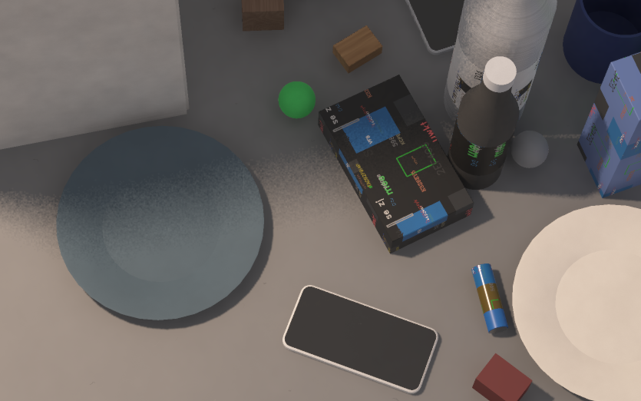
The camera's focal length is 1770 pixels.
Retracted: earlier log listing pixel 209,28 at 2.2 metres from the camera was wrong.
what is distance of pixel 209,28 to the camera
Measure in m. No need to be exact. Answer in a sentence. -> The z-distance from the camera to pixel 209,28 is 1.9 metres.
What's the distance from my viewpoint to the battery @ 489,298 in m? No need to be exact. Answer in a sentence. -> Seen from the camera, the battery @ 489,298 lies at a depth of 1.8 metres.
